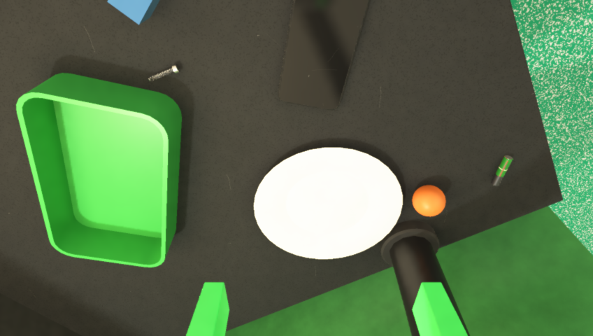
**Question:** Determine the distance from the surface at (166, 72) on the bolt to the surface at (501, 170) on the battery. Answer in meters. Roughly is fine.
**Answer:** 0.44

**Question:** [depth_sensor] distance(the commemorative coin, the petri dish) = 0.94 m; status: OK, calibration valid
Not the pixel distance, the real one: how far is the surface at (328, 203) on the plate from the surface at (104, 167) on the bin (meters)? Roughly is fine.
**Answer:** 0.31

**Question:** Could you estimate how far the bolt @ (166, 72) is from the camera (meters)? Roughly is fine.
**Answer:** 0.38

